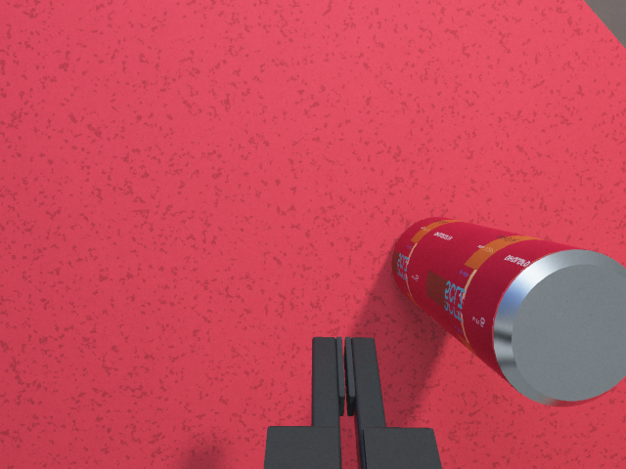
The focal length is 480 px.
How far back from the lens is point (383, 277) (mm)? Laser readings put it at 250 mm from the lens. 250 mm
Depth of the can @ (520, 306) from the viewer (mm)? 131 mm
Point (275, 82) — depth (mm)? 233 mm
